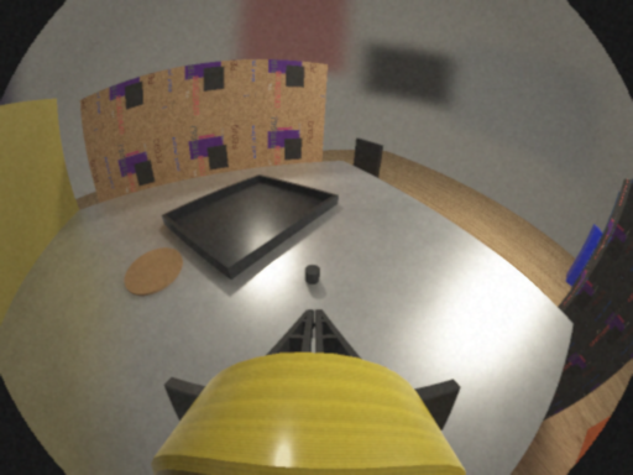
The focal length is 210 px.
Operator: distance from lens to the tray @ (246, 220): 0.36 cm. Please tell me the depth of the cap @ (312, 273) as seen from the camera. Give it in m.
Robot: 0.239 metres
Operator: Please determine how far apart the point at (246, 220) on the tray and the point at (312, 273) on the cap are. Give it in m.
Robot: 0.18 metres
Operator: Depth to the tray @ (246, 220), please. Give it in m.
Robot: It looks closer to 0.357 metres, so I'd double-check that 0.36 cm.
